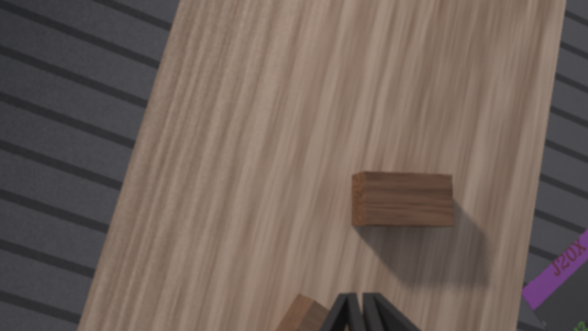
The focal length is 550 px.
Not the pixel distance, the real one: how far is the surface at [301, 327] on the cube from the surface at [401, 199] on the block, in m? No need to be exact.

approx. 0.09 meters

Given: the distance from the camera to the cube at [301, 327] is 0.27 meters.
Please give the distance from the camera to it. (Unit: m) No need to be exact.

0.27 meters

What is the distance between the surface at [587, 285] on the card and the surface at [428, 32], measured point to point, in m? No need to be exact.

approx. 0.19 meters

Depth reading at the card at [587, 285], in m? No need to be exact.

approx. 0.35 meters

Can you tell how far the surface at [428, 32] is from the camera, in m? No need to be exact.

approx. 0.35 meters

